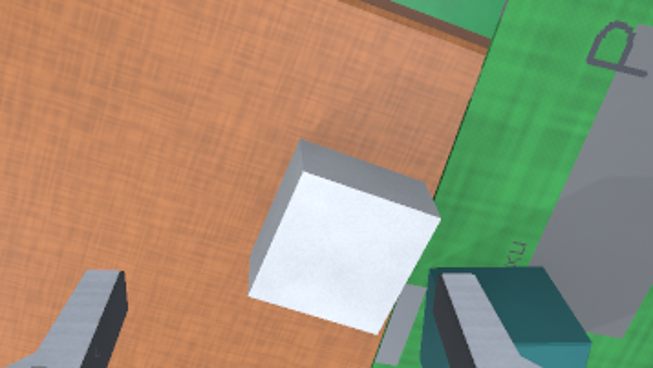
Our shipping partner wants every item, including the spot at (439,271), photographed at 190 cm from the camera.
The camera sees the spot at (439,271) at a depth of 23.3 cm.
